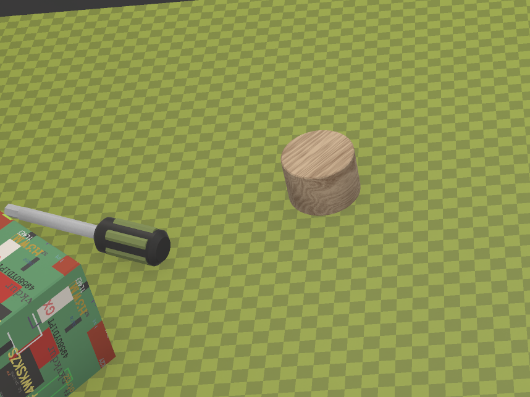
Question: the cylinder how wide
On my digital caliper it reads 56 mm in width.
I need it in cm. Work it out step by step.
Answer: Real size = 5.6 cm (from the question)
There's nothing to calculate: the width is 5.6 cm.
